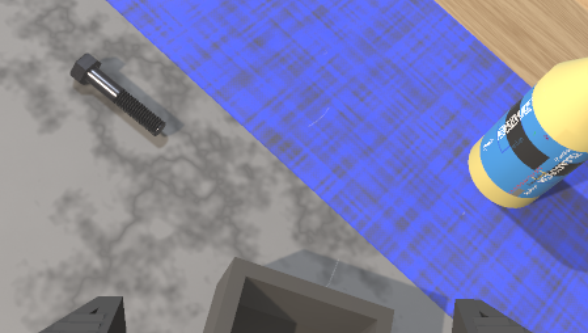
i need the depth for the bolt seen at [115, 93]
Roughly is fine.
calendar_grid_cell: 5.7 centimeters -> 46 centimeters
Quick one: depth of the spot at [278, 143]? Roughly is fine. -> 49 centimeters
